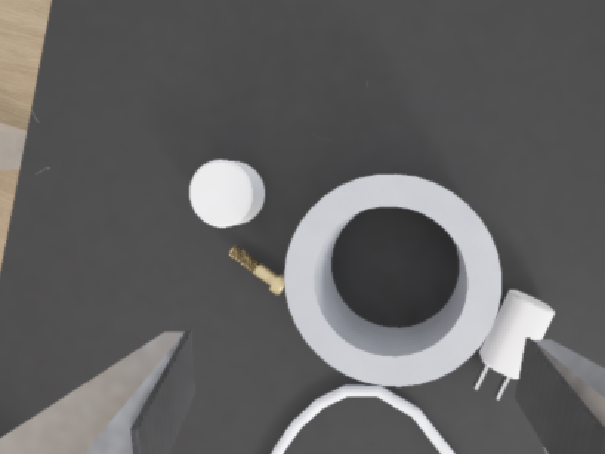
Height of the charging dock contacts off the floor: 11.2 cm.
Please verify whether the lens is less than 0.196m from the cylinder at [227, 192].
no
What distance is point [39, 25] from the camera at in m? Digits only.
1.317
